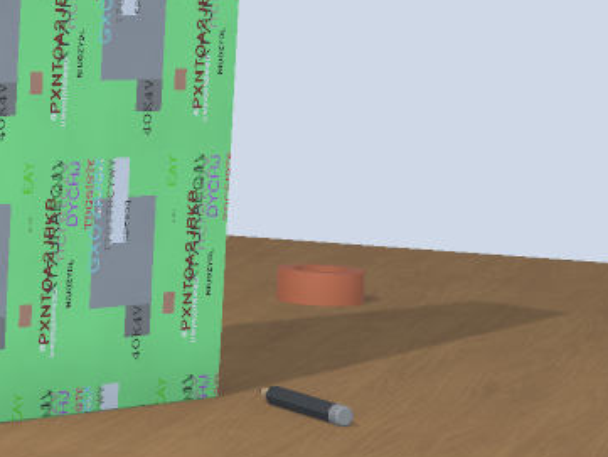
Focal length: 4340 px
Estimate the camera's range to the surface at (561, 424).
The camera is separated from the surface at (561, 424) by 2.06m.
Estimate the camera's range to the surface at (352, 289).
In camera coordinates, the surface at (352, 289) has a depth of 2.52m.
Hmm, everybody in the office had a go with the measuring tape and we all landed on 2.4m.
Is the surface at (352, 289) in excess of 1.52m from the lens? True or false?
True
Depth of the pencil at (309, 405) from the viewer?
The camera sees the pencil at (309, 405) at a depth of 1.93m.
